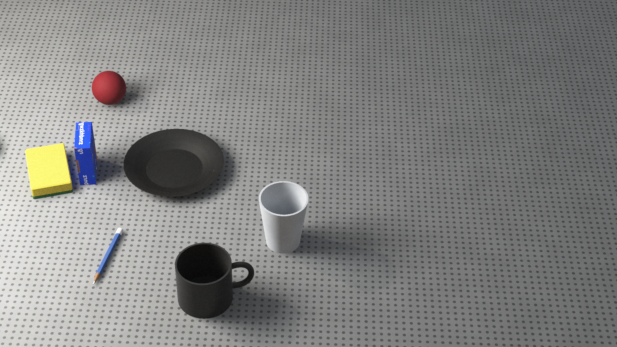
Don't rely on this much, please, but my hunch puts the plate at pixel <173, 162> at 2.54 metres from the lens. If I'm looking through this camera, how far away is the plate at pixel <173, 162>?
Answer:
about 2.02 metres
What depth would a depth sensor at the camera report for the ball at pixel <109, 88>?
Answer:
about 2.09 metres
